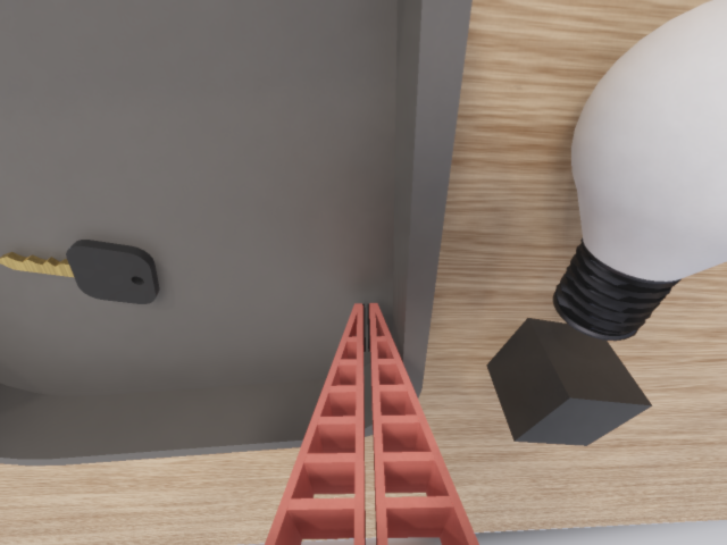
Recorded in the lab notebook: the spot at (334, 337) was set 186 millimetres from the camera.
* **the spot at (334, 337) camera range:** 186 millimetres
